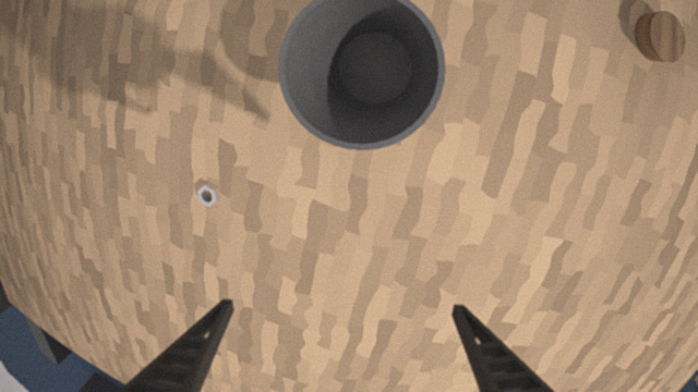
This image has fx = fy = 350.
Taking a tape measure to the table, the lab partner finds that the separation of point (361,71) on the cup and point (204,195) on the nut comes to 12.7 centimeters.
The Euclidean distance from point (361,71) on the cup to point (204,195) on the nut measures 12.7 centimeters.
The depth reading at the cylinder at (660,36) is 12.1 centimeters.
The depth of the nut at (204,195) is 21.5 centimeters.
